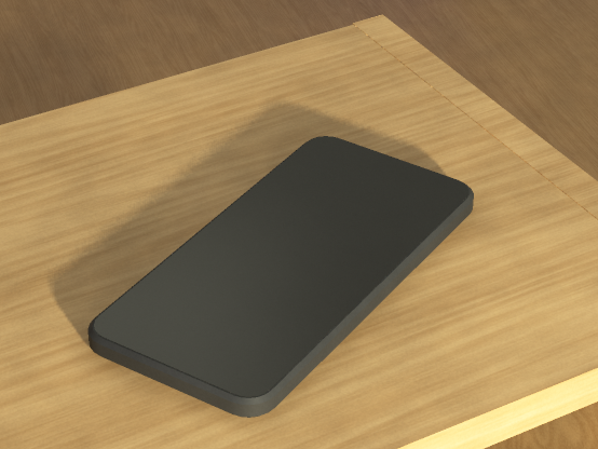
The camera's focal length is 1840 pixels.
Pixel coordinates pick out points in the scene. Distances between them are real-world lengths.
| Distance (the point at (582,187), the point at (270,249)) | 5 inches |
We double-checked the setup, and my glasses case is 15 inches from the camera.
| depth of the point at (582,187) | 27 inches |
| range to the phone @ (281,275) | 25 inches |
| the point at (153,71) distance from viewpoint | 107 inches |
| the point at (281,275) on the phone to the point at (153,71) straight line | 84 inches |
